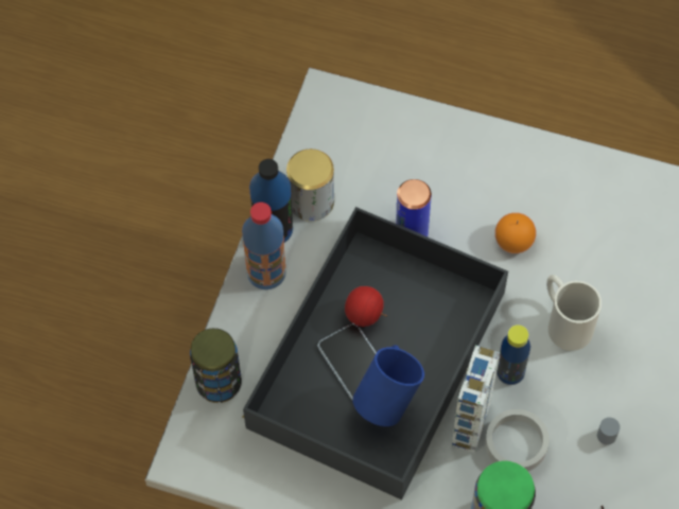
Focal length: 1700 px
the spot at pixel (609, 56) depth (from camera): 3.6 m
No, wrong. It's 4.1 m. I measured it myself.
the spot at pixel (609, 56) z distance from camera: 4.1 m
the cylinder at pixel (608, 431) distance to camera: 2.8 m
